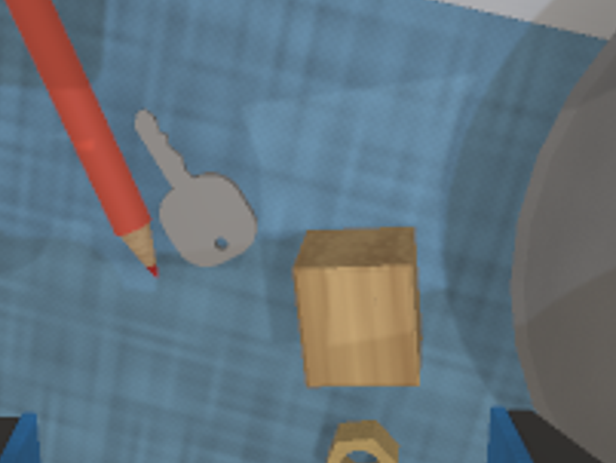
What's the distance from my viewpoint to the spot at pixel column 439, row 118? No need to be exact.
Approx. 23cm
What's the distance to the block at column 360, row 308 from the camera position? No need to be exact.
Approx. 23cm
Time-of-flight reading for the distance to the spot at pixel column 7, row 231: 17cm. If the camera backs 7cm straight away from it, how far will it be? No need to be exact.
24cm
